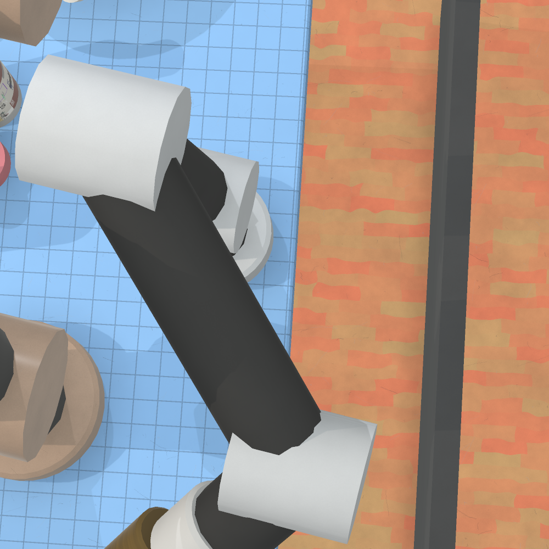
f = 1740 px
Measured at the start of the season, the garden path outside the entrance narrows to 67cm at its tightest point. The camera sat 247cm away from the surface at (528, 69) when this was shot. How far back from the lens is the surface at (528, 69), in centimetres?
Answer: 247
